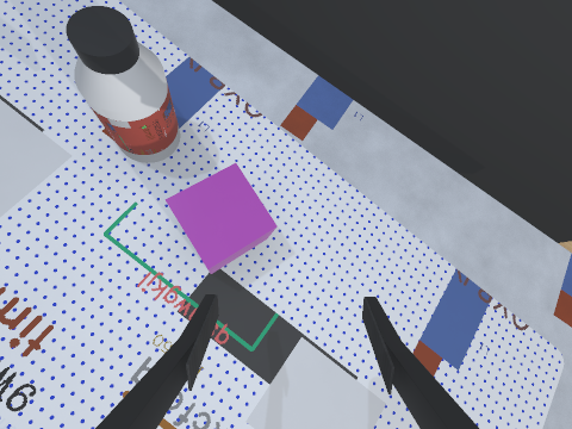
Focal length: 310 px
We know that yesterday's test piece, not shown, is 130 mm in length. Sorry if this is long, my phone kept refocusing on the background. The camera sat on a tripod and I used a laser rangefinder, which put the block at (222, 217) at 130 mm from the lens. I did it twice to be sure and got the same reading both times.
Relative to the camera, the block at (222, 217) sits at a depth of 130 mm.
